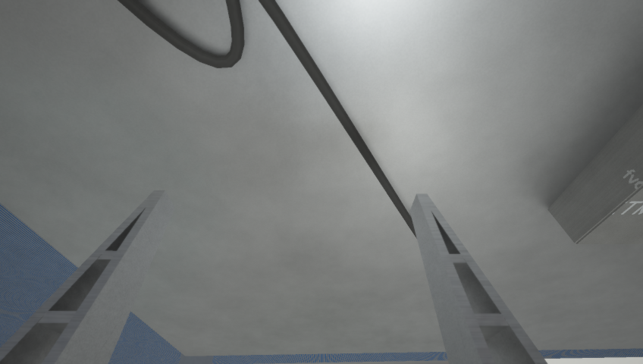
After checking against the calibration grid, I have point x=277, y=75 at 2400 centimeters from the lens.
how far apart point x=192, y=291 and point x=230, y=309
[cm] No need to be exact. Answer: 6 centimeters
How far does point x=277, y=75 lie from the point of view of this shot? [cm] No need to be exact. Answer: 2400 centimeters can't be right. It looks like about 13 centimeters.
